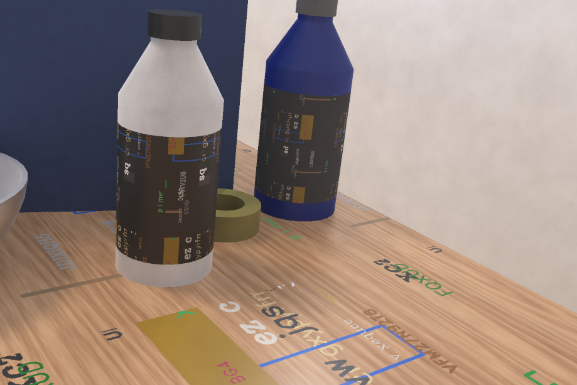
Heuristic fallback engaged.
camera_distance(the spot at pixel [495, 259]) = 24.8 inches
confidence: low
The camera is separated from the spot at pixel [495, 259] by 29.8 inches.
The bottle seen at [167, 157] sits 14.6 inches from the camera.
